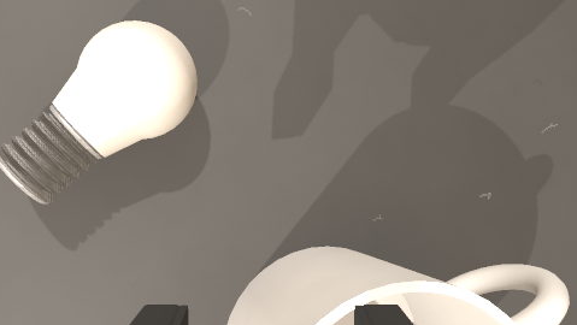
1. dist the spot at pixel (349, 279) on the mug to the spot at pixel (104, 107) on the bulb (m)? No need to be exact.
0.1
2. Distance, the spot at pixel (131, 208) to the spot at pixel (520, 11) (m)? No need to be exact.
0.2
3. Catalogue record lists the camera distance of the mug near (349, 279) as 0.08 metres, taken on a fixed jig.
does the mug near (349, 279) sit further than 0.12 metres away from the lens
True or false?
False
